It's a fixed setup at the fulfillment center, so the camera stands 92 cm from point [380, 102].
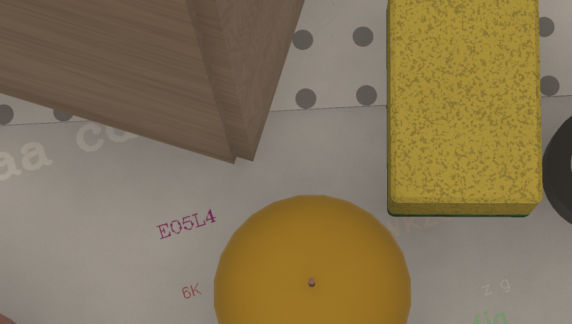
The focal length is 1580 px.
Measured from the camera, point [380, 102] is 92 cm away.
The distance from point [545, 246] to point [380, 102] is 12.6 cm.
